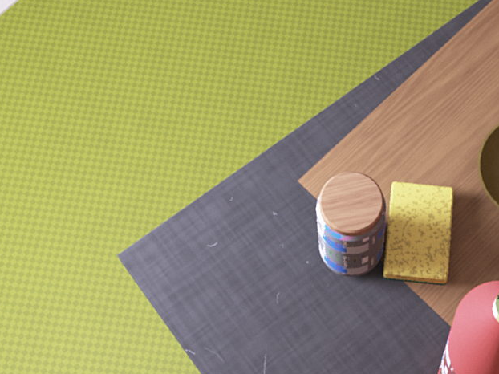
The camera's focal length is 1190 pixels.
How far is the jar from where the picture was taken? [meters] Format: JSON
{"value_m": 1.21}
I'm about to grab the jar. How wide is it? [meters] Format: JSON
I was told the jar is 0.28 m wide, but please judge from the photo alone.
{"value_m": 0.07}
